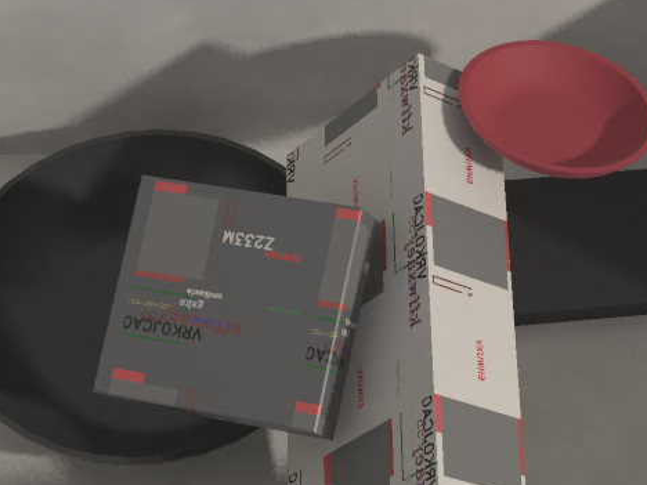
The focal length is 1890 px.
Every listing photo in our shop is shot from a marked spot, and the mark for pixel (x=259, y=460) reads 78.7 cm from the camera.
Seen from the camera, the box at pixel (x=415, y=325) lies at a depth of 67.6 cm.
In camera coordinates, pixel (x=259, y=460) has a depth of 78.7 cm.
